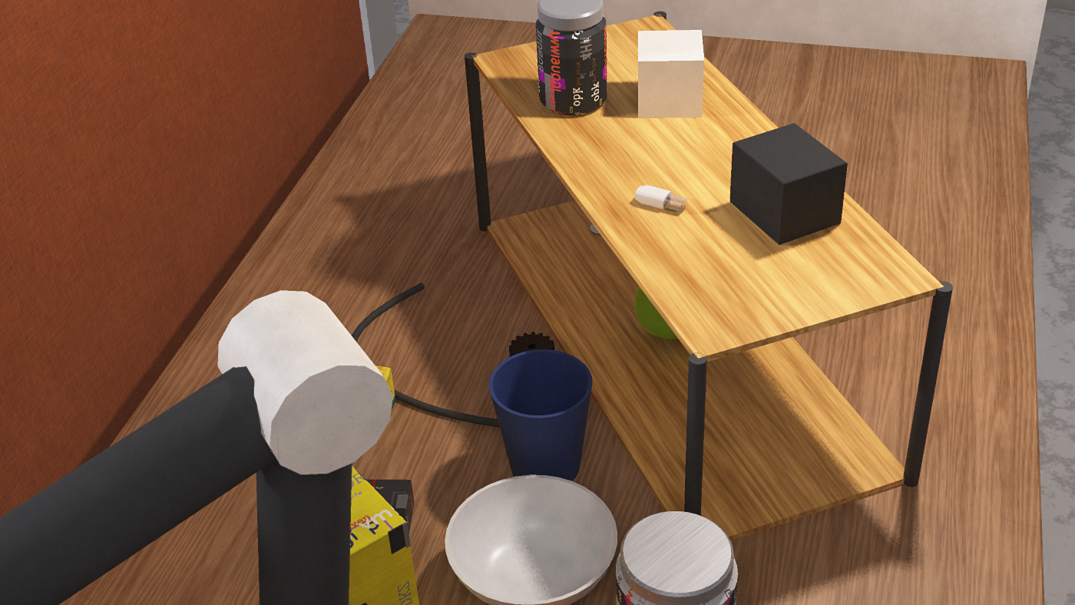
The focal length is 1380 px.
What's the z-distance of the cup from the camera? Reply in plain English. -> Roughly 118 centimeters.
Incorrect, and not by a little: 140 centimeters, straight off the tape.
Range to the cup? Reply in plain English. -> 140 centimeters, going by the figure you gave.
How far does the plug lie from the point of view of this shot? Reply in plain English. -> That's 132 centimeters.
